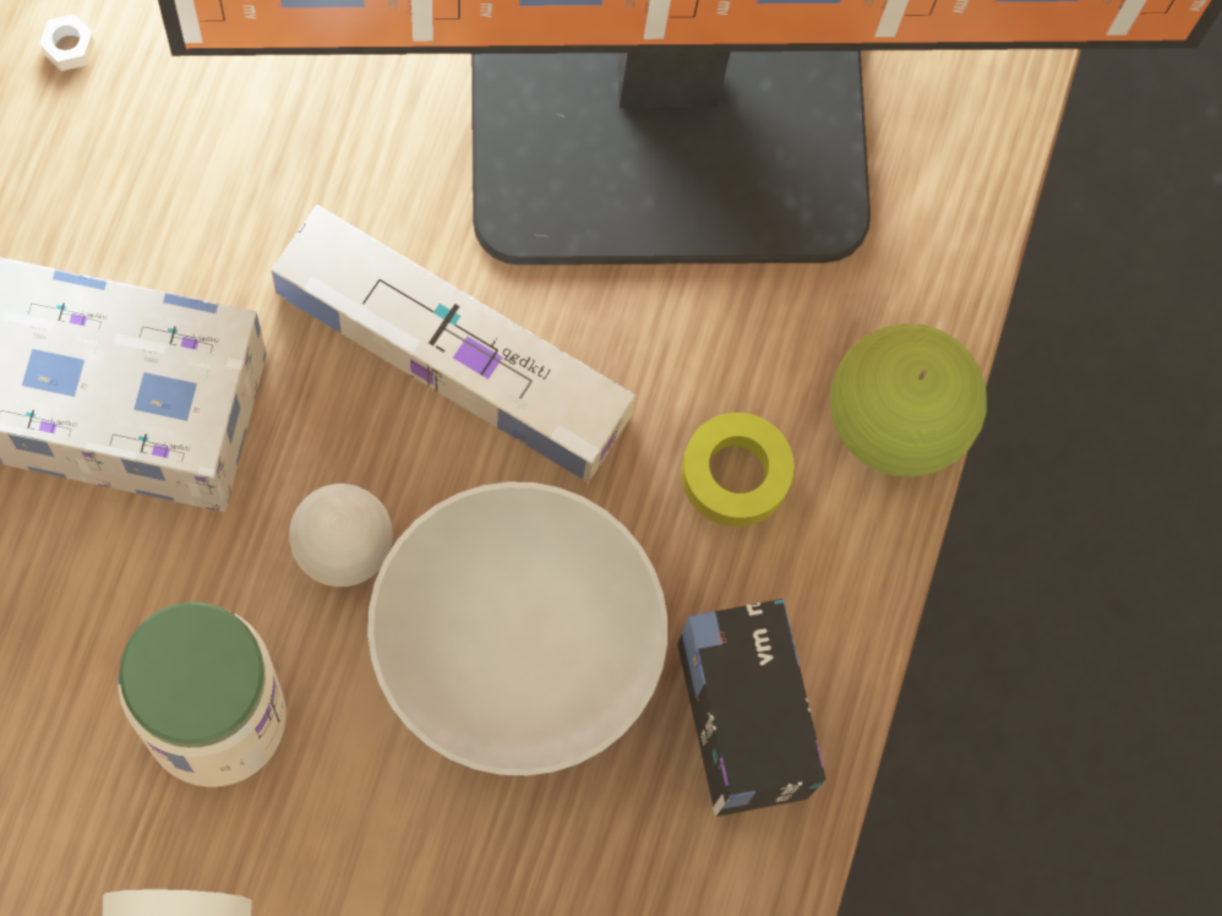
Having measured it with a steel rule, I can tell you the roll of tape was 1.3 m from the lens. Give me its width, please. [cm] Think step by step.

Distance ≈ 130.0 cm (your figure)
Endpoints: (687, 448), (786, 490)
Span in pixels = √((786 - 687)² + (490 - 448)²) = 108 px
Focal length ≈ 2420 px
Real span = distance × span in pixels / focal length = 130.0 × 108 / 2420 = 5.8 cm
